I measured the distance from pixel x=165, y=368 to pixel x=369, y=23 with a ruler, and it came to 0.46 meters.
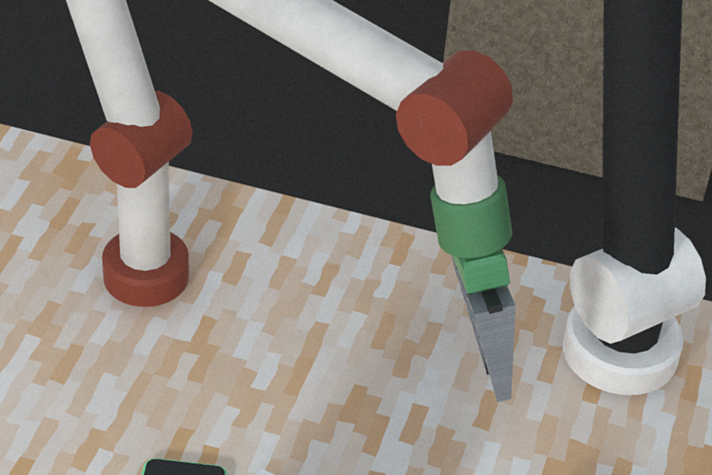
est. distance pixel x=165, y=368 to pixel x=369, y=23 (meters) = 0.46
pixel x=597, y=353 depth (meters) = 1.65
